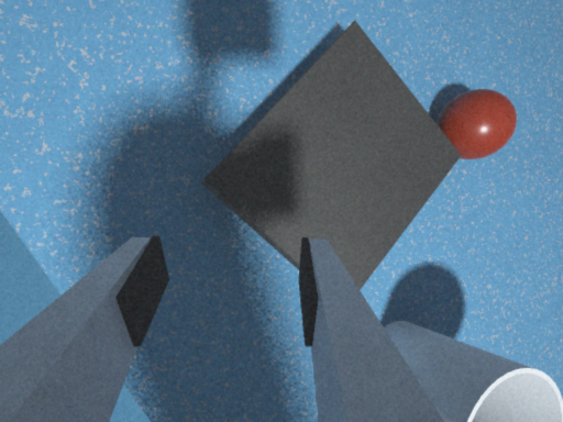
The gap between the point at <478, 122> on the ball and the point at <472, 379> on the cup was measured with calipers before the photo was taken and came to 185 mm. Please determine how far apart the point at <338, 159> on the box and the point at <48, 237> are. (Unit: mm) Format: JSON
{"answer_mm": 200}
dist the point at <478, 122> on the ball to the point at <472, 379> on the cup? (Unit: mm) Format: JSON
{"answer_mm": 185}
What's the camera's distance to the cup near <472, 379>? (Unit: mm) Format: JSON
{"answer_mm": 180}
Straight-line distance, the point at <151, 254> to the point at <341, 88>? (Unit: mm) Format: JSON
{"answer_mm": 174}
